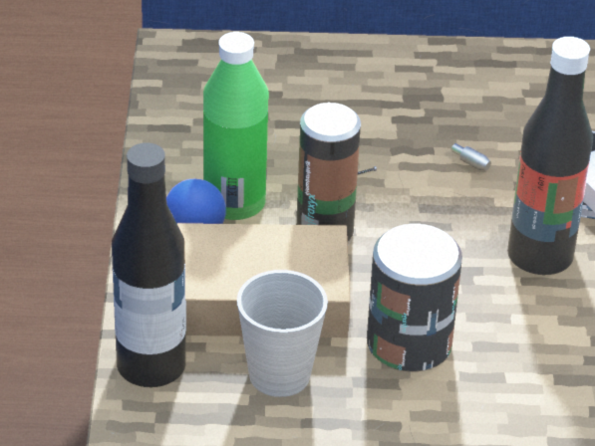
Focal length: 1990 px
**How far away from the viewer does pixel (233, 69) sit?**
5.8 feet

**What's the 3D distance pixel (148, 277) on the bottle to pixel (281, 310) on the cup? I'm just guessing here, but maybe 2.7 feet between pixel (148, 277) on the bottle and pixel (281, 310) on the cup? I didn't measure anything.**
0.5 feet

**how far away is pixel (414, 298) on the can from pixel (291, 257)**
0.5 feet

